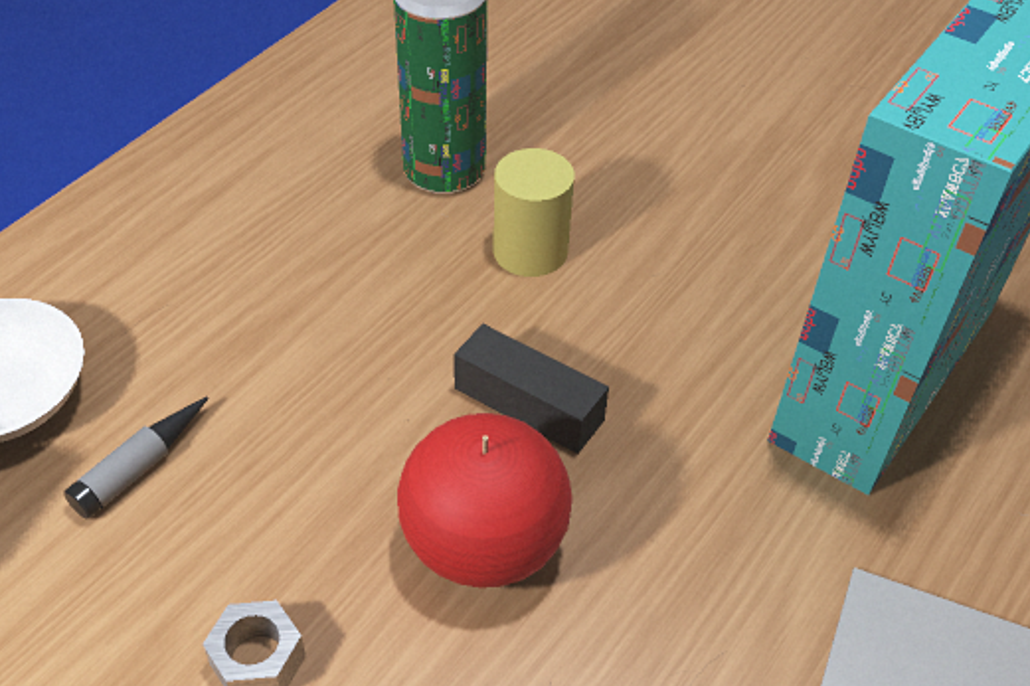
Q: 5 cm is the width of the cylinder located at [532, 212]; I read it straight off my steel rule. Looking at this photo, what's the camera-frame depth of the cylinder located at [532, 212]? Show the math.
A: Real span ≈ 5.0 cm (as stated)
Edges: (495, 212), (570, 212)
Span in pixels = 570 - 495 = 75 px
Focal length ≈ 1200 px
Distance = focal length × real span / span in pixels = 1200 × 5.0 / 75 = 80.0 cm
